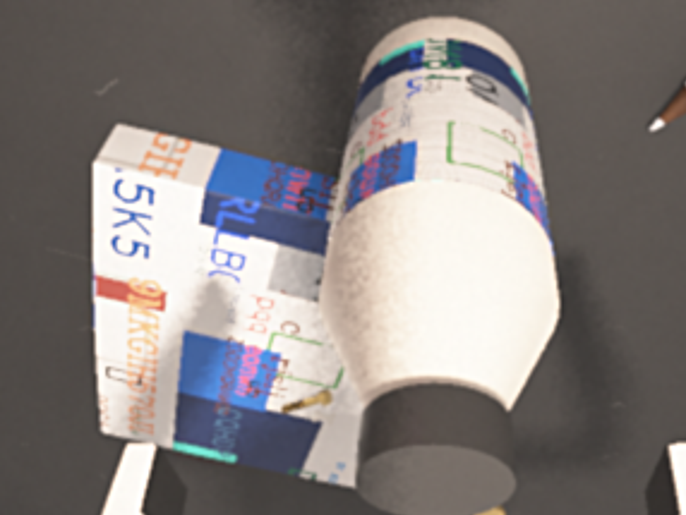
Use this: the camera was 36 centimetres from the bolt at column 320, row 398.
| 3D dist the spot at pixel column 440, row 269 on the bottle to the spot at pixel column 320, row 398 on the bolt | 21.5 centimetres |
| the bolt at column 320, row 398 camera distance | 36 centimetres |
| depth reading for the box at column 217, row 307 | 32.7 centimetres |
